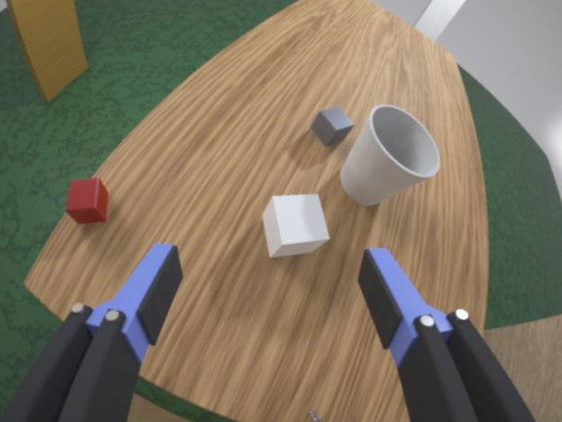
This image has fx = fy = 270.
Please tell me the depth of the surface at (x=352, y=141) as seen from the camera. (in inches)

Approximately 12.6 inches.

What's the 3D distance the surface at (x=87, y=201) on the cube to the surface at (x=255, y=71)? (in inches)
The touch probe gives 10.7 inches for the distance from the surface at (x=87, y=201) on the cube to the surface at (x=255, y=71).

10.7 inches.

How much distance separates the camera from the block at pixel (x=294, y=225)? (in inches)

Approximately 8.1 inches.

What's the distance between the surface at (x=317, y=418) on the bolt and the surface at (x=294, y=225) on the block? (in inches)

Approximately 6.7 inches.

